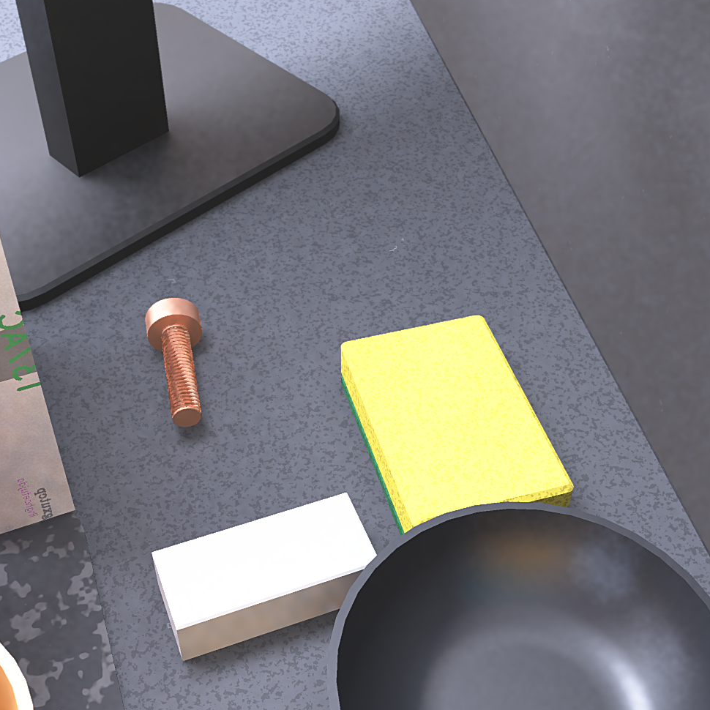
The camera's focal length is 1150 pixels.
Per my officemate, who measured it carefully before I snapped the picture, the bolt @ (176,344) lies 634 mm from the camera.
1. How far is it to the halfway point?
317 mm
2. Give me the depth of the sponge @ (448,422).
584 mm
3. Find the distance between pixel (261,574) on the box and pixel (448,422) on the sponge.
127 mm
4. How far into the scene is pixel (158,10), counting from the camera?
899 mm
